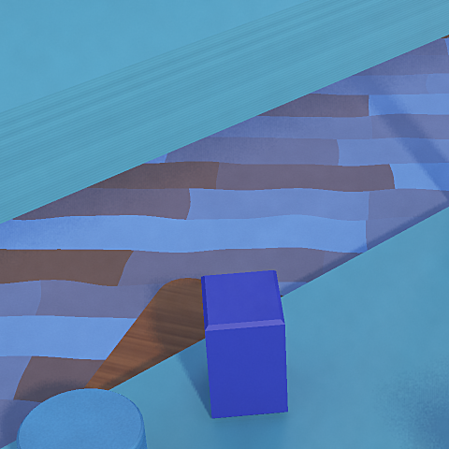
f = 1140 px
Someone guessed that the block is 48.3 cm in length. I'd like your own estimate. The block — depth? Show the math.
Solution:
Actual size ~ 5.2 cm
Opposite edges: (240, 273), (251, 414)
Apparent size = sqrt((251 - 240)**2 + (414 - 273)**2) = 141 px
Distance = focal length * actual size / apparent size = 1140 * 5.2 / 141 = 42.0 cm
